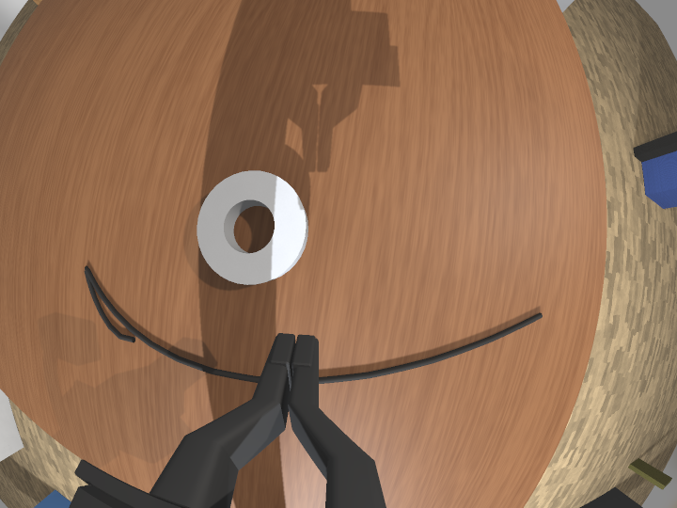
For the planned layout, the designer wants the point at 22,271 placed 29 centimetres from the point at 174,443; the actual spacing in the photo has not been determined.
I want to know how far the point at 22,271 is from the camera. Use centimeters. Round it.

Approximately 17 centimetres

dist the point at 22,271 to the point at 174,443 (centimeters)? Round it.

Approximately 25 centimetres

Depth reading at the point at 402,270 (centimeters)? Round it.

Approximately 18 centimetres

